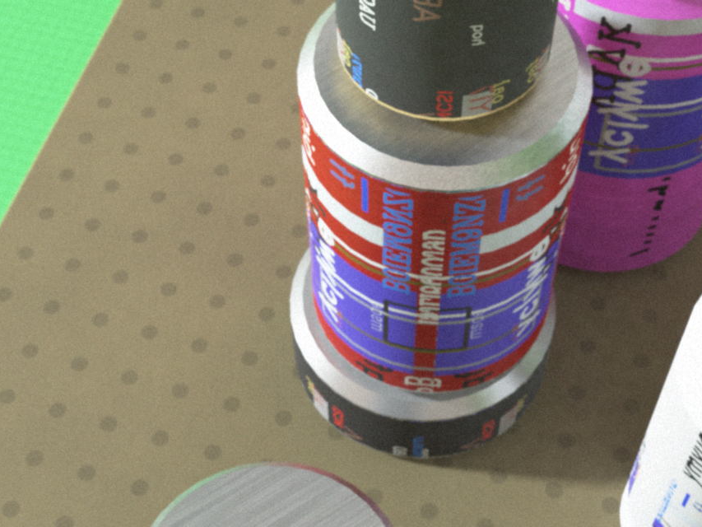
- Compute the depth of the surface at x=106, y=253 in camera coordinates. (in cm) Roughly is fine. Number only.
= 48
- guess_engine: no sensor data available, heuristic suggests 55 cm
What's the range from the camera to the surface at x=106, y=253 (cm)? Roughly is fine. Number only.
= 48
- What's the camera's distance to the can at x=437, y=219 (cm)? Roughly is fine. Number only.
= 32
